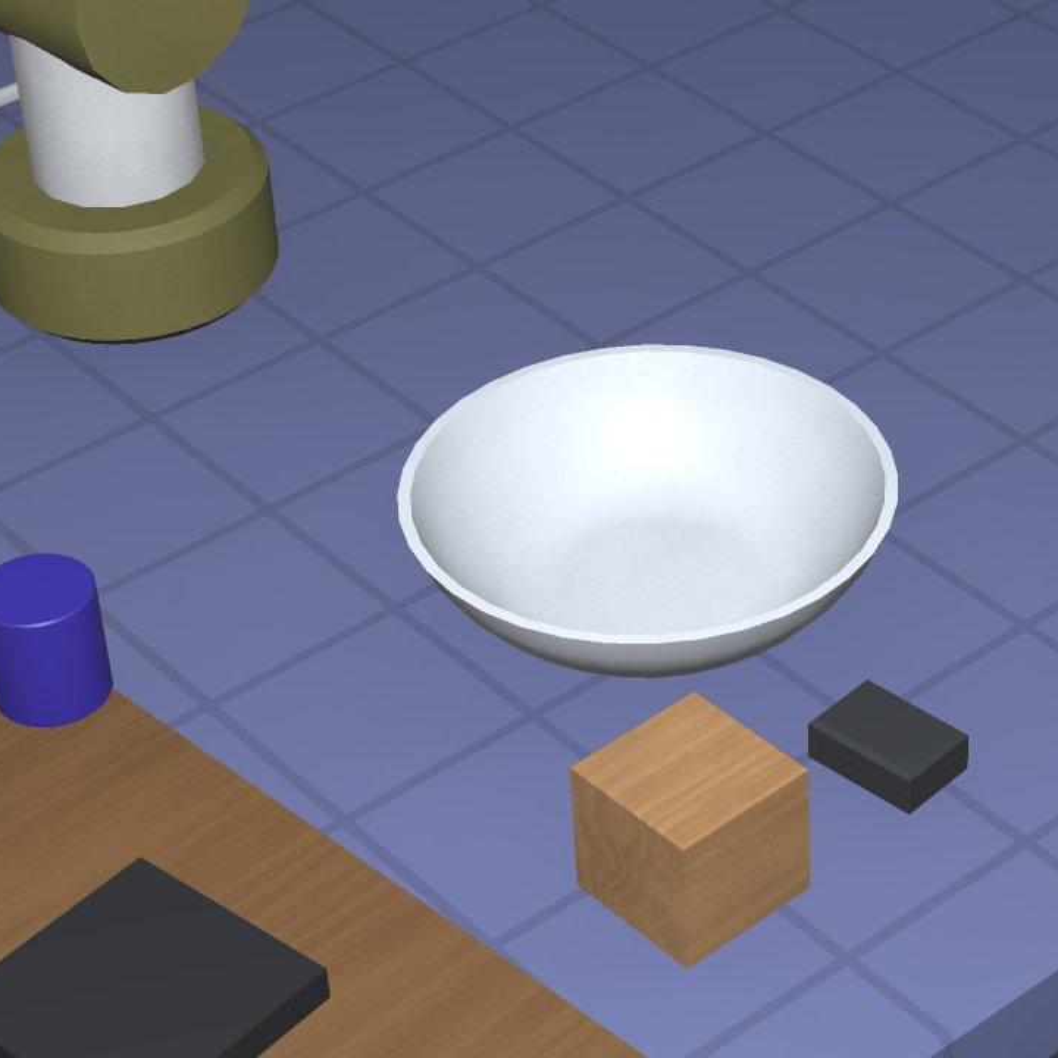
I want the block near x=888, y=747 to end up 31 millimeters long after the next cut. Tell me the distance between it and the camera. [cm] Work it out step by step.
Actual size ≈ 3.2 cm
Edge pixels: (826, 710), (948, 781)
Size in pixels = sqrt((948 - 826)^2 + (781 - 710)^2) = 141 px
Focal length ≈ 3270 px
Depth = focal length * actual size / size in pixels = 3270 * 3.2 / 141 = 74.2 cm
